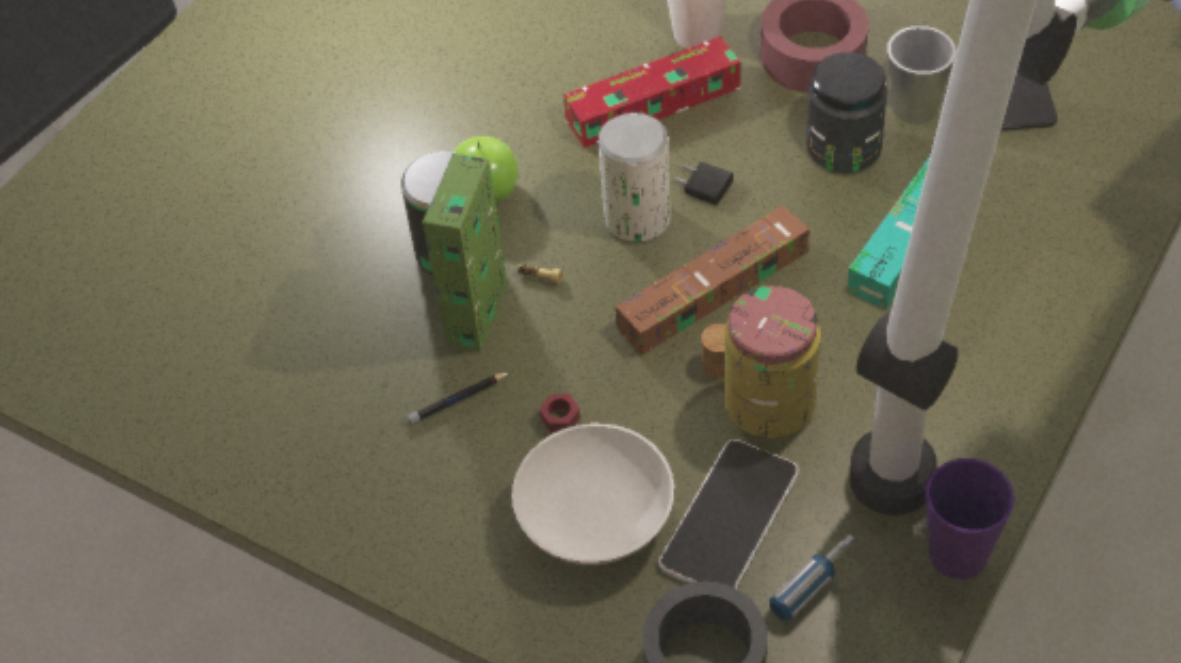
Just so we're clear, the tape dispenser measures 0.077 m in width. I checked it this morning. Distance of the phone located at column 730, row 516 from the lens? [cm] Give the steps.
Real size: about 6.8 cm
Edge pixels: (696, 499), (764, 536)
Apparent size = sqrt((764 - 696)^2 + (536 - 499)^2) = 77 px
Focal length: about 1830 px
Depth = focal length * real size / apparent size = 1830 * 6.8 / 77 = 161.6 cm
